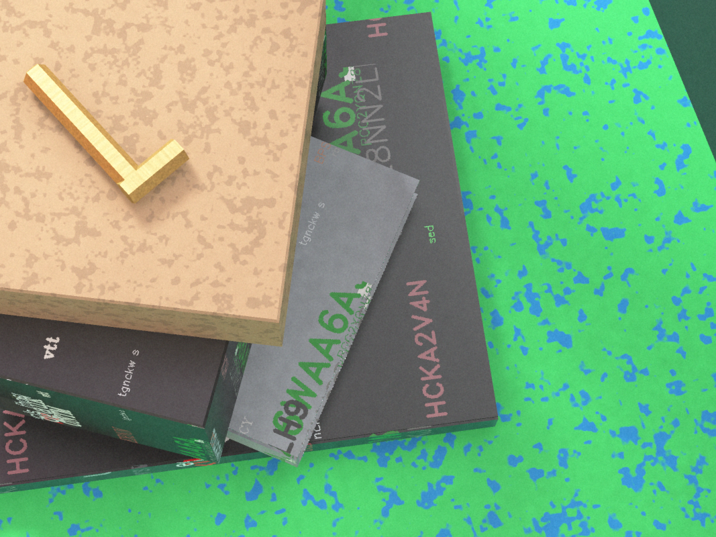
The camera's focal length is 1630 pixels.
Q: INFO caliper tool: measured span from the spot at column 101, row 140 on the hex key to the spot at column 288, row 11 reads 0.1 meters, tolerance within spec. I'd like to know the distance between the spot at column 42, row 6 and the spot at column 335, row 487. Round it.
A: approximately 0.28 meters
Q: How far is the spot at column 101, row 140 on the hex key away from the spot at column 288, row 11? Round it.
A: 0.1 meters
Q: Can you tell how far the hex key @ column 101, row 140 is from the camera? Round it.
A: approximately 0.67 meters
